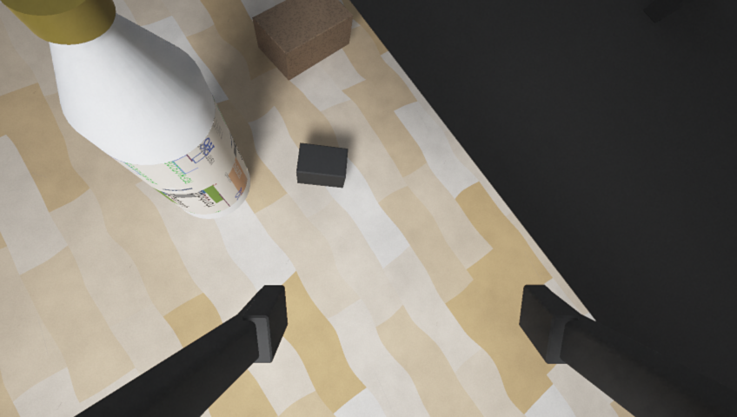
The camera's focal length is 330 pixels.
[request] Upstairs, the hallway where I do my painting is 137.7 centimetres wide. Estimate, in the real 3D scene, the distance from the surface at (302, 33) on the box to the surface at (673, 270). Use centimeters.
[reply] 134.8 centimetres
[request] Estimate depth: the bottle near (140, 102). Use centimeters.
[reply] 14.9 centimetres
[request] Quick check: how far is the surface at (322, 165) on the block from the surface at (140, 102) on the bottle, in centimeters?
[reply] 15.6 centimetres
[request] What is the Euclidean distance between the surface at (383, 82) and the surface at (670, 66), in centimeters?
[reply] 162 centimetres
